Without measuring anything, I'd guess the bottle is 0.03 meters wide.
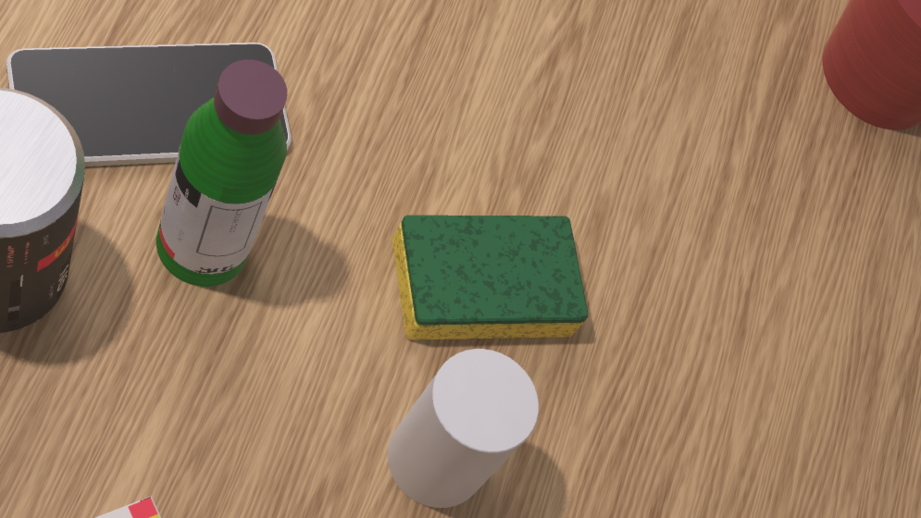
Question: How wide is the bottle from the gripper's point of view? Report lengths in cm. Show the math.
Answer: Distance from the camera ~ 71.3 cm
Edges: (177, 154), (272, 190)
Size in the image = sqrt((272 - 177)**2 + (190 - 154)**2) = 102 px
Focal length ~ 1570 px
Physical size = distance from the camera * size in the image / focal length = 71.3 * 102 / 1570 = 4.6 cm
